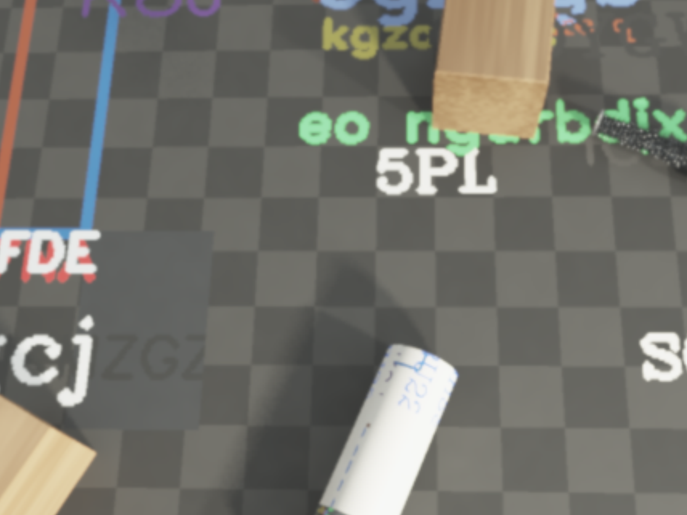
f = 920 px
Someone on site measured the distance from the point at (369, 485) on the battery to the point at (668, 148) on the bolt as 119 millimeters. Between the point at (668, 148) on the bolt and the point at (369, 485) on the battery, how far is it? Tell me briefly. Using the given value, 119 millimeters.
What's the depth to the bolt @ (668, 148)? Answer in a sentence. That's 242 millimeters.
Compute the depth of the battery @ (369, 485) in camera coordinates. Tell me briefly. 205 millimeters from the camera.
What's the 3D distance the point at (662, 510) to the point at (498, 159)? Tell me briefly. 101 millimeters
